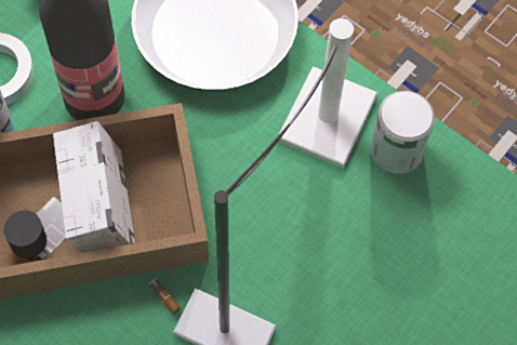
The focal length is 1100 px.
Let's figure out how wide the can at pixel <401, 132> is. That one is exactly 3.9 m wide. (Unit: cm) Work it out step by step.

3.9 m can't be right, so I'll go by the picture.
Depth: about 143.5 cm
Opposite edges: (375, 123), (427, 141)
Span in the image = sqrt((427 - 375)^2 + (141 - 123)^2) = 55 px
Real span = depth * span in the image / focal length = 143.5 * 55 / 1100 = 7.2 cm
